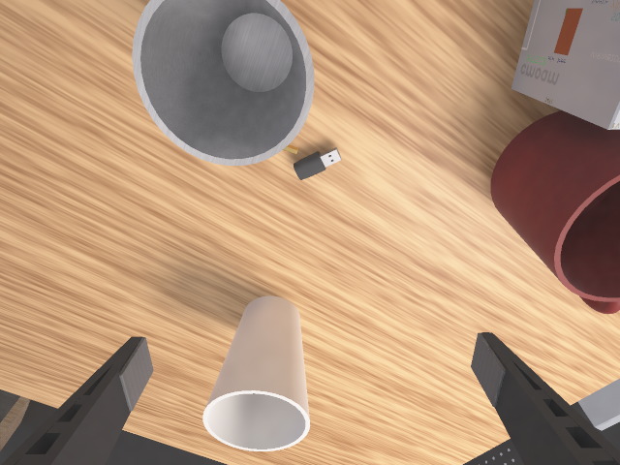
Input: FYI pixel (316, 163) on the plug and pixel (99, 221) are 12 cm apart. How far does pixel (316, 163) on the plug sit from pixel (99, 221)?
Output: 12 cm
